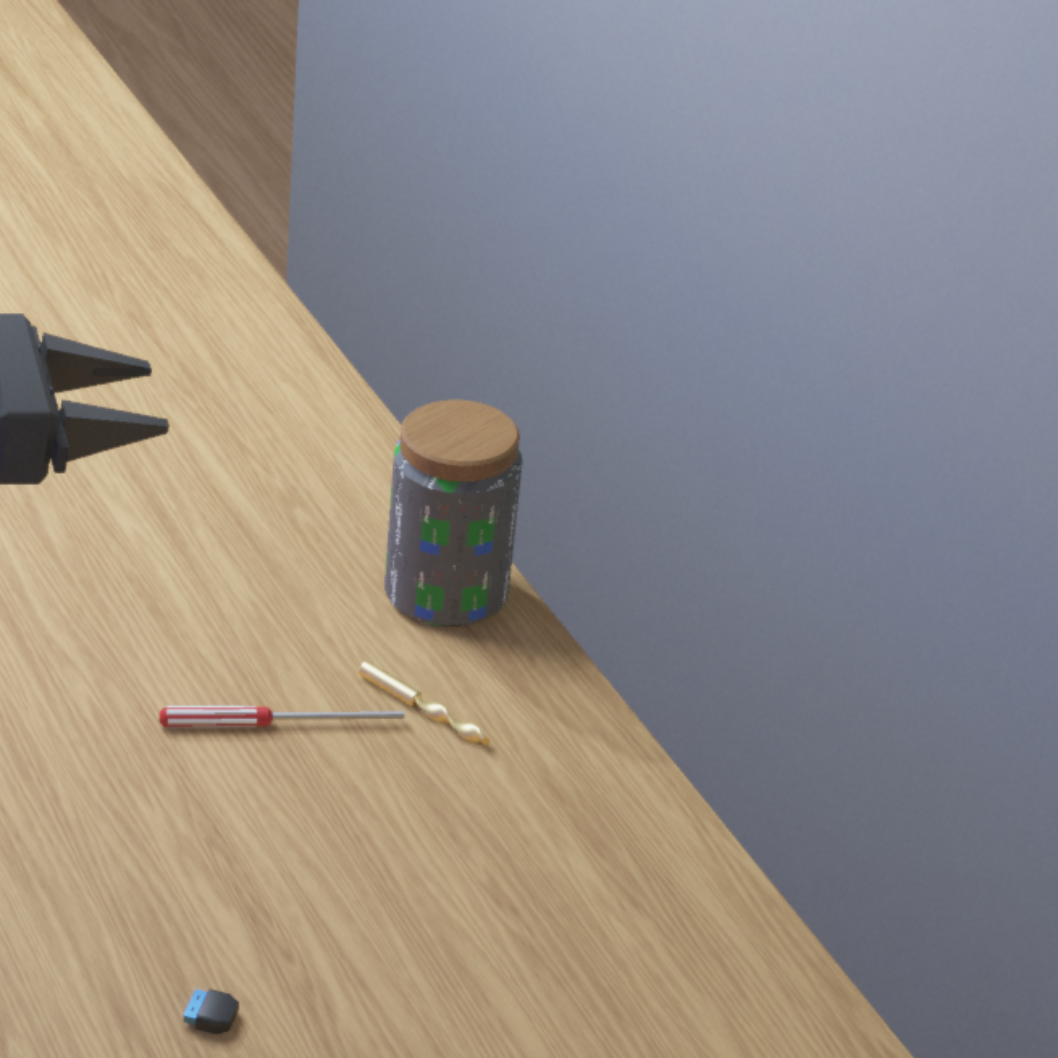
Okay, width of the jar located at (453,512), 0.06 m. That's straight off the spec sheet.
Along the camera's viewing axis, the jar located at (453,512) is 1.4 m out.
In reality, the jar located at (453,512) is 0.06 m wide.
